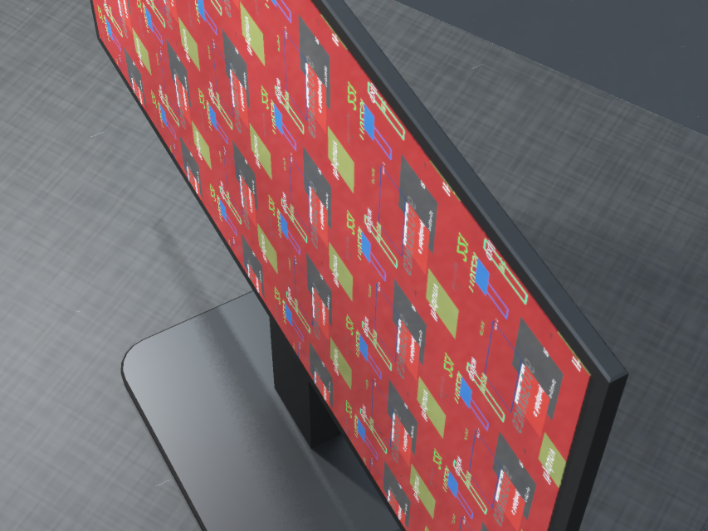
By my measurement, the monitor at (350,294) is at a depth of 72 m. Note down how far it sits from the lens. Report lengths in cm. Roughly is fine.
That 72 m doesn't fit this picture. I'd estimate 72 centimetres.
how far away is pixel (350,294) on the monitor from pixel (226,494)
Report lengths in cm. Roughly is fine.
about 30 centimetres
